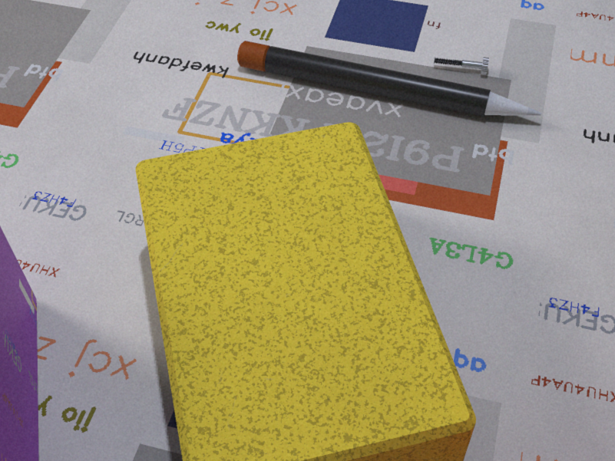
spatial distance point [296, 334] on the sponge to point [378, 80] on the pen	142 mm
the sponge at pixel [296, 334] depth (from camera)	225 mm
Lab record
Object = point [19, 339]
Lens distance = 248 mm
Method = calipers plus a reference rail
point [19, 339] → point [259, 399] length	82 mm
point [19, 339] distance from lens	248 mm
